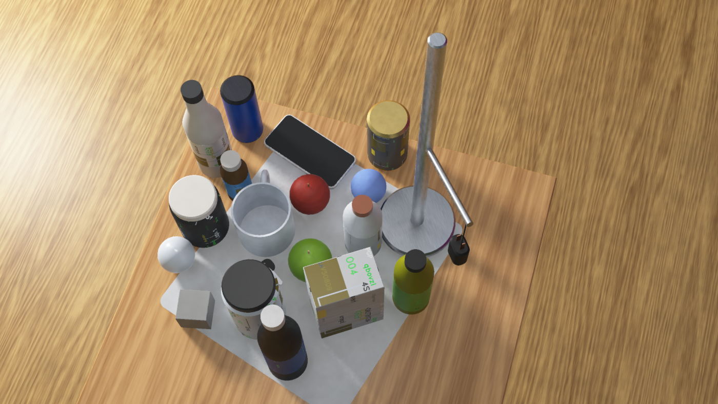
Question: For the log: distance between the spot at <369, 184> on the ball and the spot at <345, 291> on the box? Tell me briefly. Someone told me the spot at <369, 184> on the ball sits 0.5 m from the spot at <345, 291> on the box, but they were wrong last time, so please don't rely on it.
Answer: Straight line: 0.2 m.

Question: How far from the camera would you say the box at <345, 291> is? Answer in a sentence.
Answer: The box at <345, 291> sits about 1.3 m away.

